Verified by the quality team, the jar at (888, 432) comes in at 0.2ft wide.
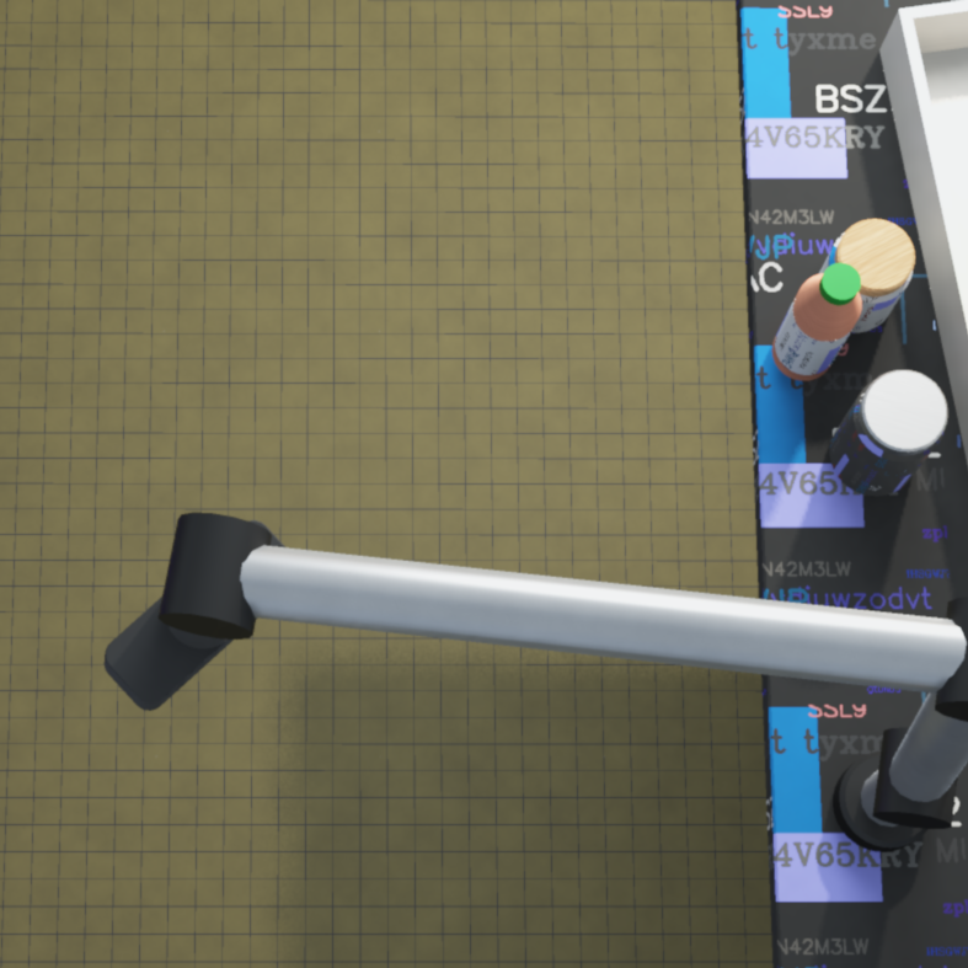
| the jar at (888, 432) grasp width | 0.2ft |
